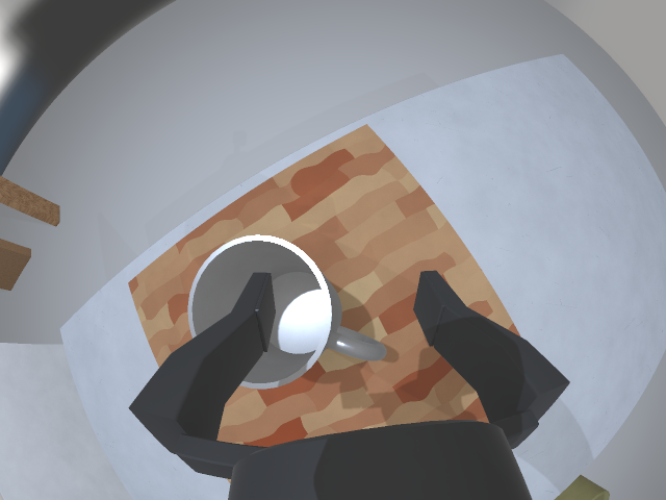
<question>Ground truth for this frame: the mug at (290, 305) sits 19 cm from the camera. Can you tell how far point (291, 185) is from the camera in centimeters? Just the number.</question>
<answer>21.6</answer>
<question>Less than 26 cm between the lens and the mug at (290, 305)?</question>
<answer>yes</answer>
